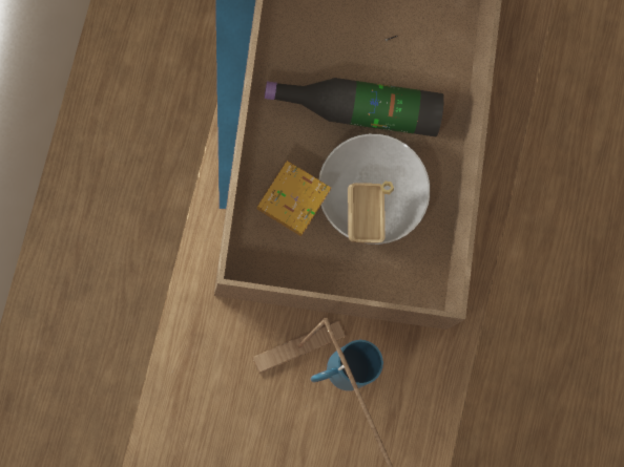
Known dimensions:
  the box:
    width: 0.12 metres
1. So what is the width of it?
0.12 metres
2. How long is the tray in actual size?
0.14 metres
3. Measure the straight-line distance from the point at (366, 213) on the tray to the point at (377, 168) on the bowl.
0.16 metres
